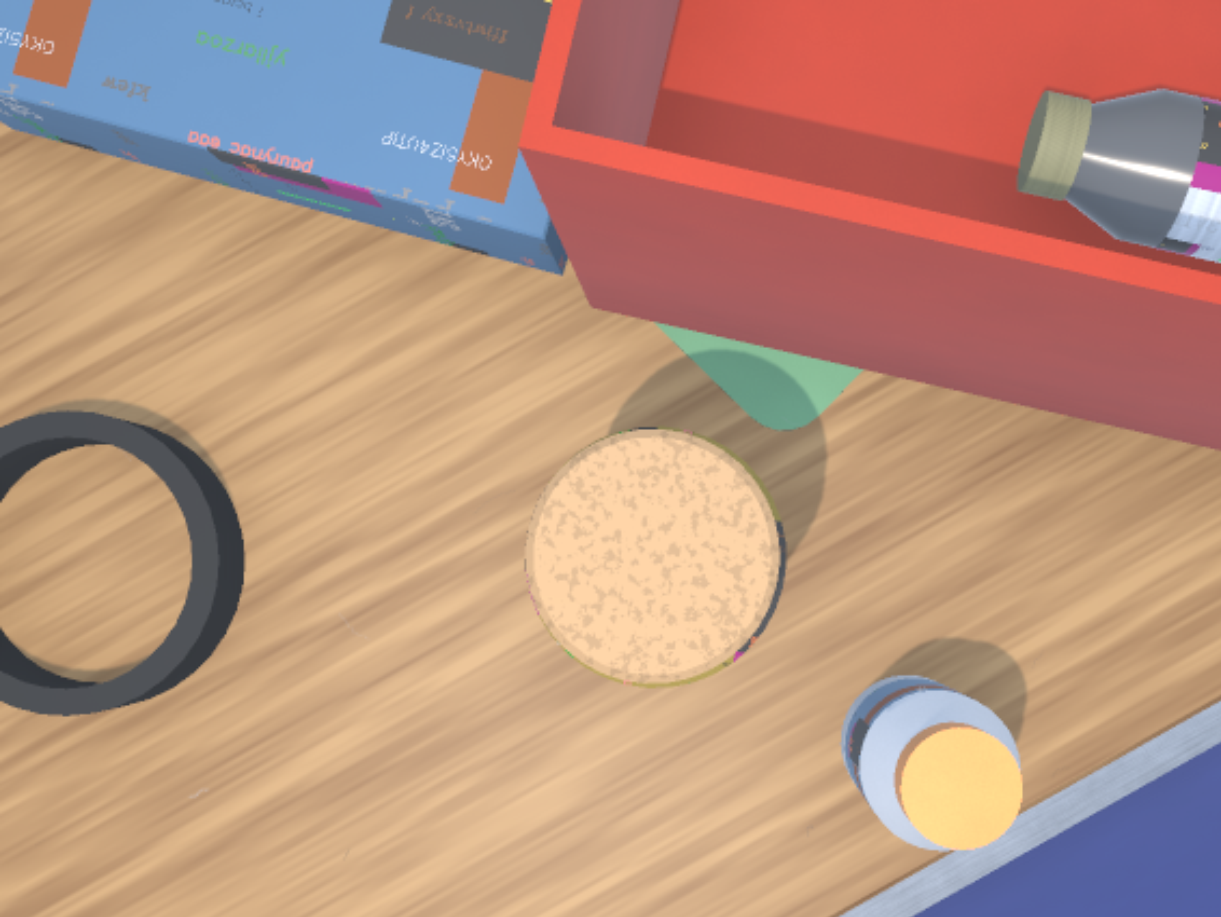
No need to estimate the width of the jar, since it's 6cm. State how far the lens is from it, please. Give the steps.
True size ≈ 6.0 cm, as given
Opposite edges: (527, 557), (784, 557)
Size in pixels = 784 - 527 = 257 px
Focal length ≈ 1410 px
Distance = focal length * true size / size in pixels = 1410 * 6.0 / 257 = 32.9 cm
